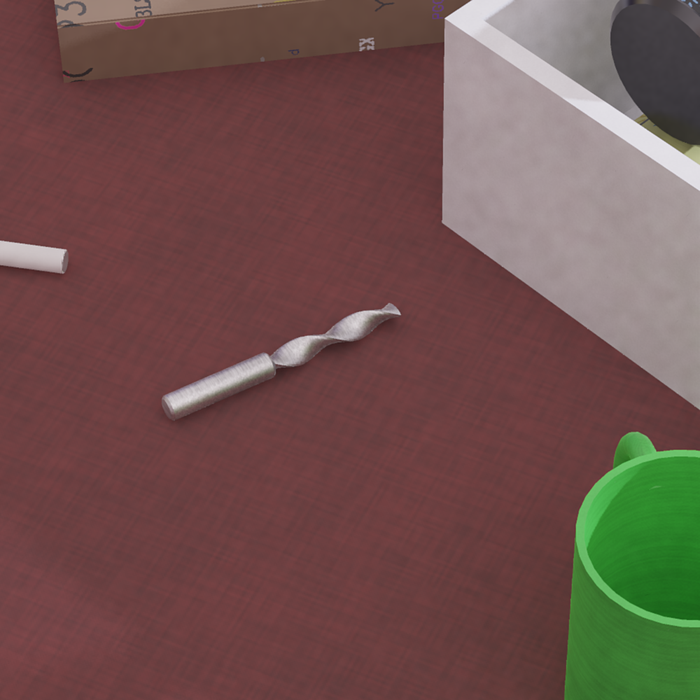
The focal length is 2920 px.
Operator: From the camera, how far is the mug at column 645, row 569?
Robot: roughly 43.8 inches
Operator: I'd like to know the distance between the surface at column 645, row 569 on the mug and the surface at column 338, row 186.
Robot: roughly 10.9 inches
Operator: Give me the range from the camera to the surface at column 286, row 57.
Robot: roughly 53.7 inches
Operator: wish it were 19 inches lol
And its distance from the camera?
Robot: roughly 53.7 inches
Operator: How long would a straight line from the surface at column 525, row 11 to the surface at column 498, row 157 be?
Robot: roughly 2.4 inches
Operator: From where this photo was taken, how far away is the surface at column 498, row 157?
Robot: roughly 48.4 inches
